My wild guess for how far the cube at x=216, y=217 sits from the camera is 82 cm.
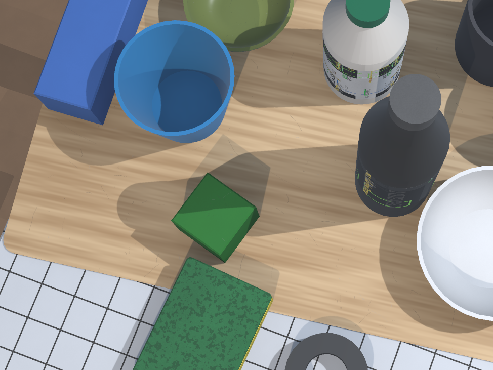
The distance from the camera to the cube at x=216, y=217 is 80.4 cm.
